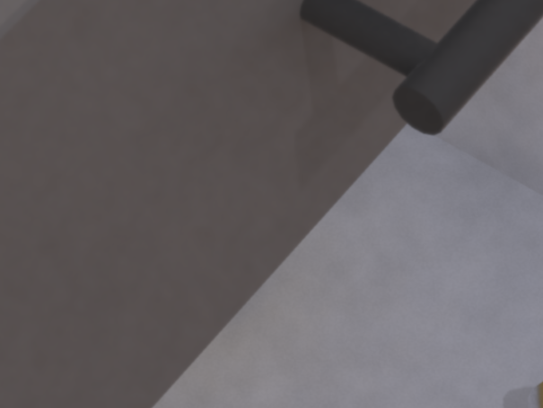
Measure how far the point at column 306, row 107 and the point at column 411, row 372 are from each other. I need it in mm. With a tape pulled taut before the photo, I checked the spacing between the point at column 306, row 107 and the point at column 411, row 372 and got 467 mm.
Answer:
467 mm.
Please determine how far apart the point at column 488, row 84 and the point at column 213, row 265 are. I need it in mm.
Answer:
~492 mm.
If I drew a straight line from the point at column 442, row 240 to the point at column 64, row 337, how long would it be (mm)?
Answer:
~554 mm.
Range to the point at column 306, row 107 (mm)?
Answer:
~739 mm.
